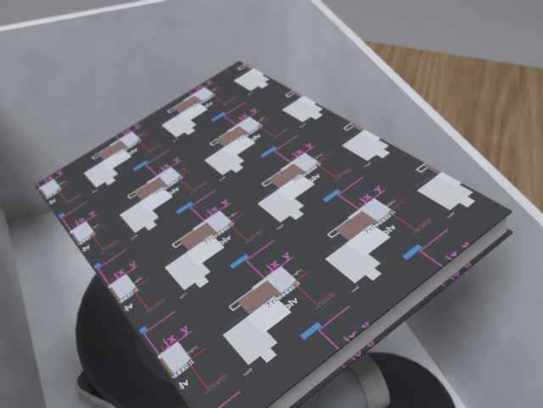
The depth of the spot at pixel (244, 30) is 51 cm.
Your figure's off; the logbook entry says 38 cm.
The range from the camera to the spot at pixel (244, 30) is 38 cm.
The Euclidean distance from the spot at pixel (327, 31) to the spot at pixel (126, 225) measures 16 cm.
